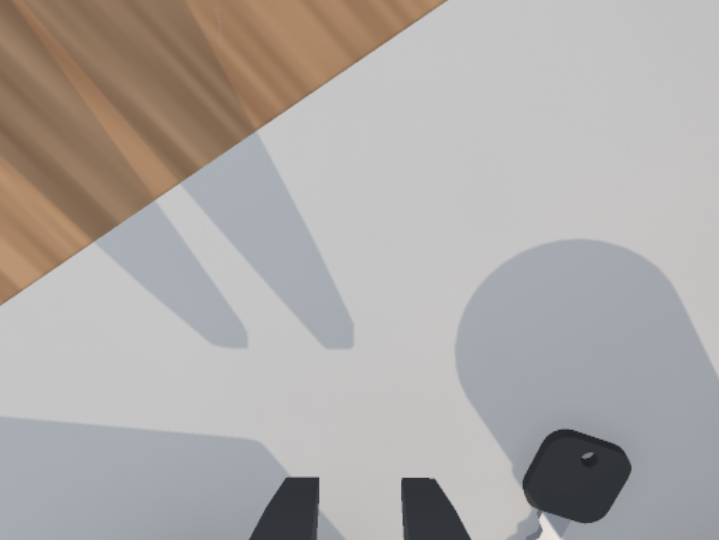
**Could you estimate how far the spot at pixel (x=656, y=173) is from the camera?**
6 in

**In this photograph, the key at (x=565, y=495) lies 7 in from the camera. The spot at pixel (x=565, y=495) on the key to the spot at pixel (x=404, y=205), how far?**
3 in

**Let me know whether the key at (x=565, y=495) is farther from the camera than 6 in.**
yes

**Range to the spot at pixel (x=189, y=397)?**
7 in

